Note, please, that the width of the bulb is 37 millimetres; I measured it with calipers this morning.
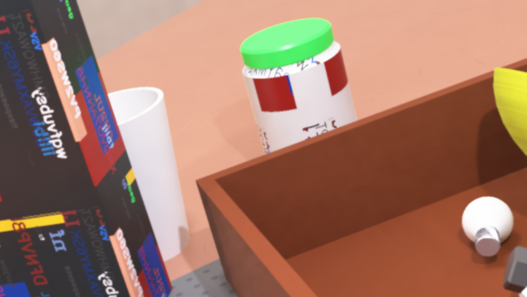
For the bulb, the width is 37 millimetres.
